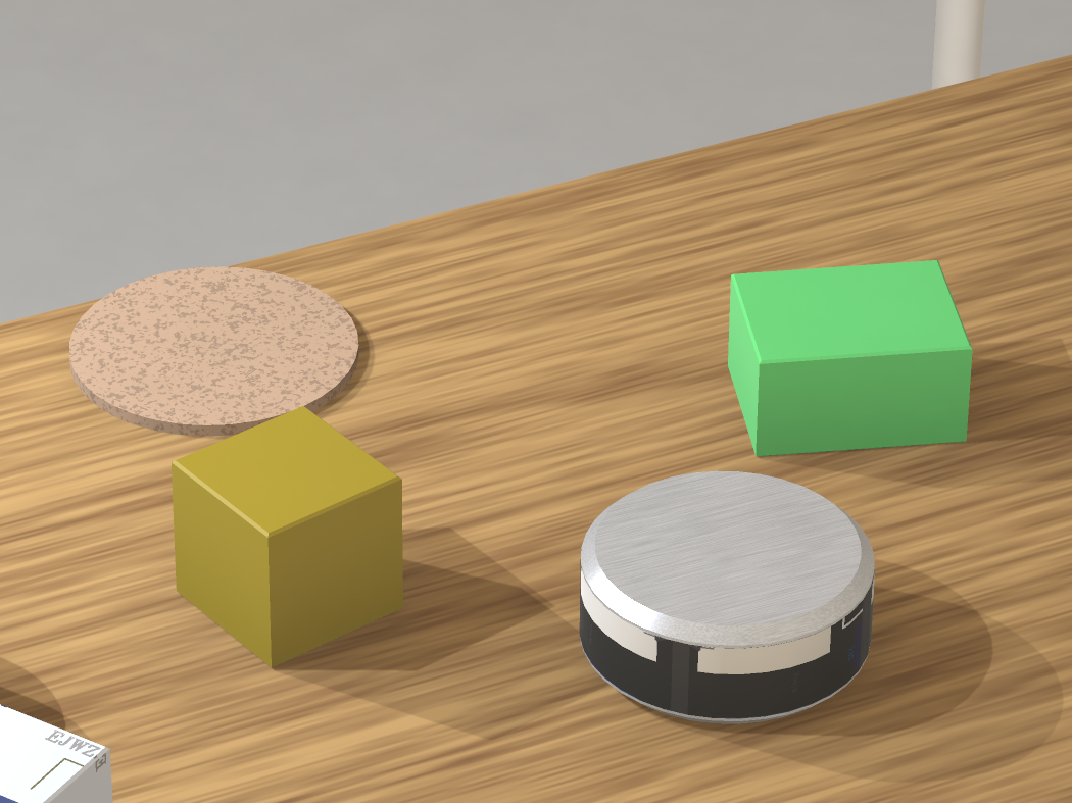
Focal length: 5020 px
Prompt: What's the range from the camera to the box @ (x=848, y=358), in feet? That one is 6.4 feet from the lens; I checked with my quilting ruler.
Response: 6.4 feet, going by the figure you gave.

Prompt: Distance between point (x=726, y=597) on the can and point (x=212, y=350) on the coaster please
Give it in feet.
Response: It comes to 1 foot.

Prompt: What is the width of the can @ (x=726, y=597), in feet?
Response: 0.4 feet

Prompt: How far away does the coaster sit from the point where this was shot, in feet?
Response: 6.7 feet from the camera.

